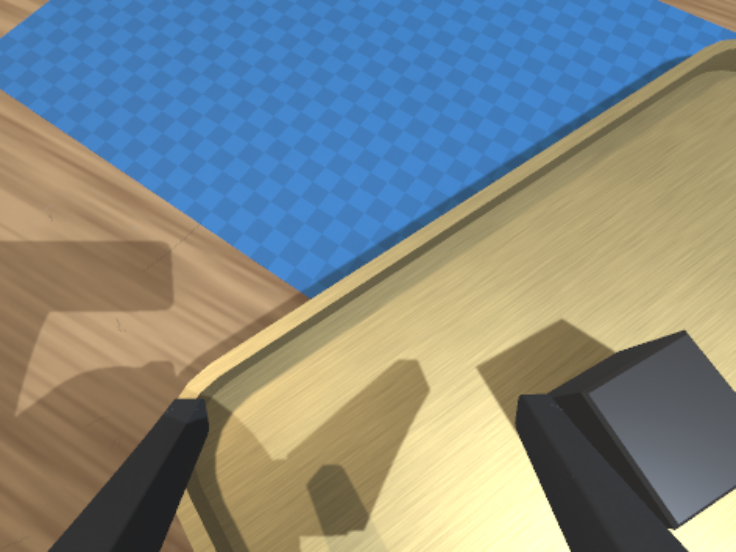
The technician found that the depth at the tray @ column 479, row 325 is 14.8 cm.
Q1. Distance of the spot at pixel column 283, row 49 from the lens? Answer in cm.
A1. 19.2

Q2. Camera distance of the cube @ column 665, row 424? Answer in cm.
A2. 10.6

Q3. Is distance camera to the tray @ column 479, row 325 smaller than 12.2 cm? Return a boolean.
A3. False

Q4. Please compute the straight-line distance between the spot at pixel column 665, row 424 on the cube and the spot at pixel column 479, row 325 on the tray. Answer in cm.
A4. 5.7

